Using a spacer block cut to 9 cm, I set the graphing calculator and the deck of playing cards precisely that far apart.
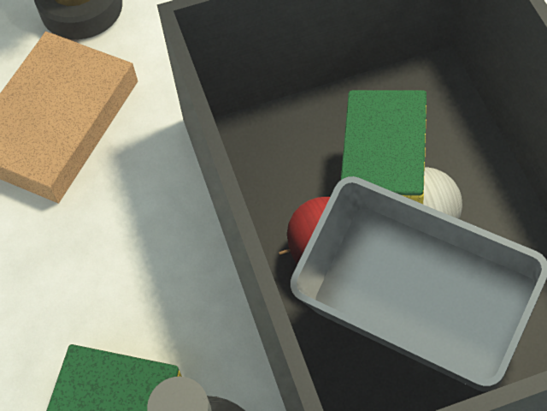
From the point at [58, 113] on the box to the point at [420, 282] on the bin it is 39 cm.
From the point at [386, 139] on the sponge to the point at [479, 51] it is 17 cm.
